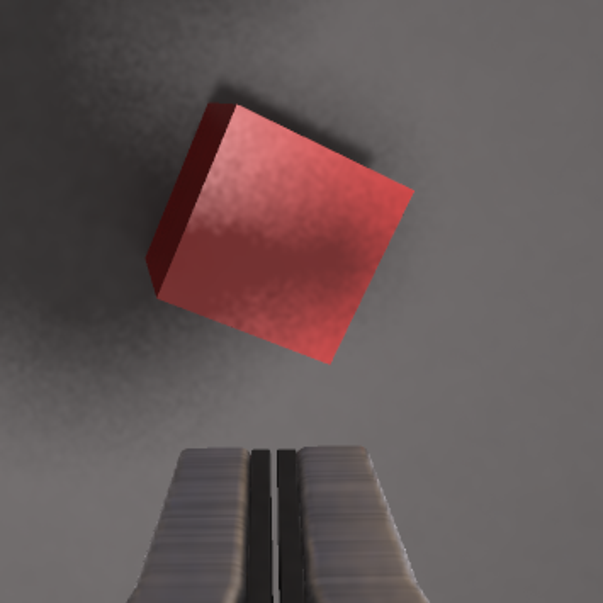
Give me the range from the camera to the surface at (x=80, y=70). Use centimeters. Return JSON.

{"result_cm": 22}

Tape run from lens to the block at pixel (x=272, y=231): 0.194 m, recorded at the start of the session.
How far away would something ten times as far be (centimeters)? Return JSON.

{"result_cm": 194}

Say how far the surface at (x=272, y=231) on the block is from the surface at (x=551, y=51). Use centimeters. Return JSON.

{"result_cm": 12.3}

